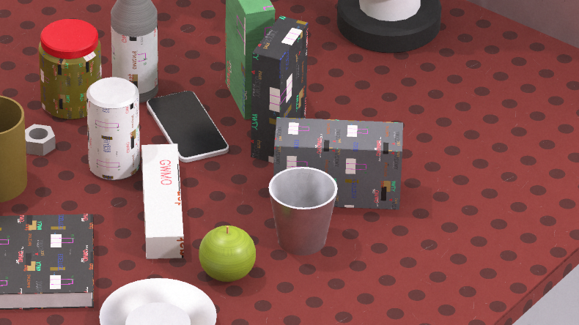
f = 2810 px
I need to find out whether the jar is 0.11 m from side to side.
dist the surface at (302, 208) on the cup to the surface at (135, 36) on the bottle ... 0.39 m.
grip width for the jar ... 0.08 m.
